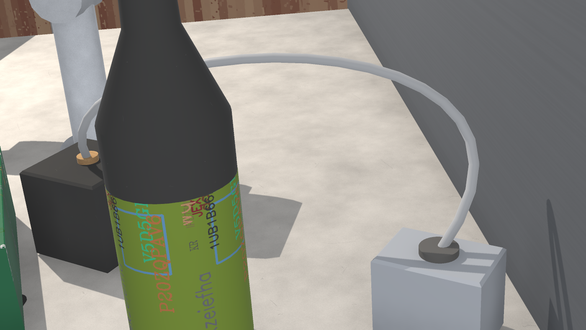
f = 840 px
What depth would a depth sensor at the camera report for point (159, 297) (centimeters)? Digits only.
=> 47.6
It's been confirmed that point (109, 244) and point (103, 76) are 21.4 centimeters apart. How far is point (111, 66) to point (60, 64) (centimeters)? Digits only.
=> 38.4
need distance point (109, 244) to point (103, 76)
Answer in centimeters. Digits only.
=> 21.4
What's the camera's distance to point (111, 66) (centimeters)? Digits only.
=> 45.1
